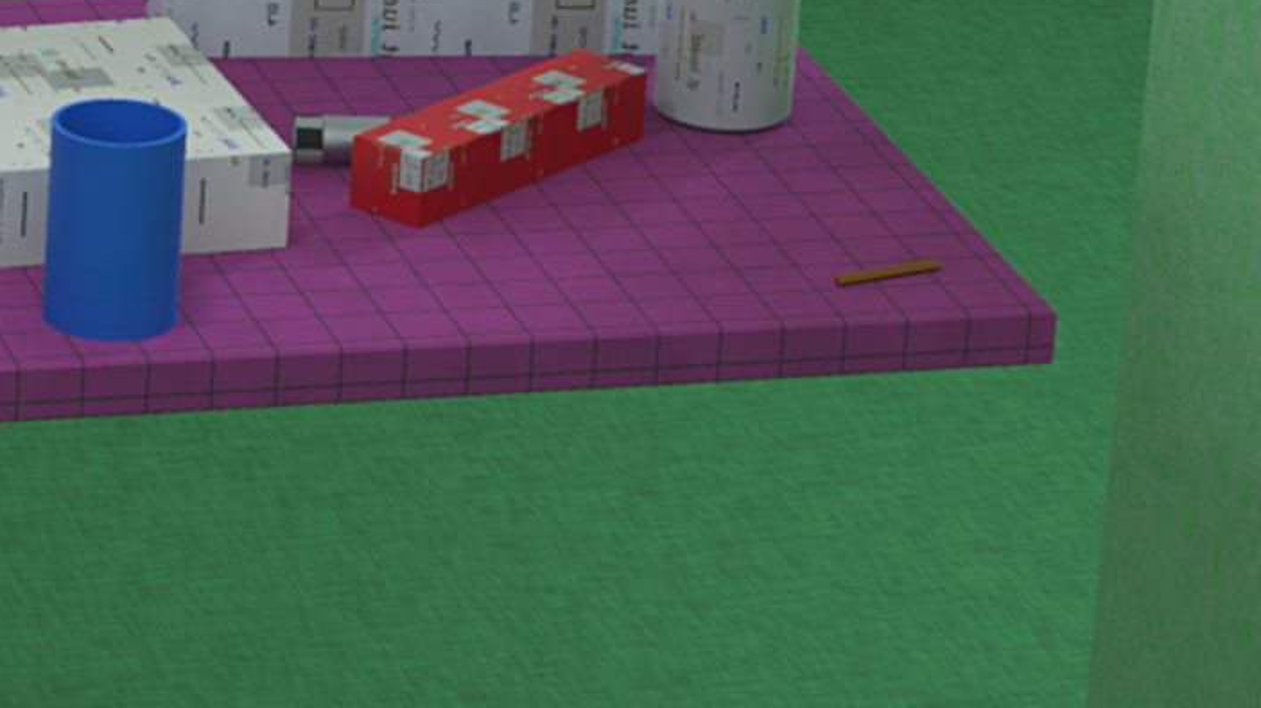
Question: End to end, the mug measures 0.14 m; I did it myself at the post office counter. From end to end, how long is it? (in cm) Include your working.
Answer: Real size ~ 14.0 cm (as stated)
So the length is 14.0 cm.
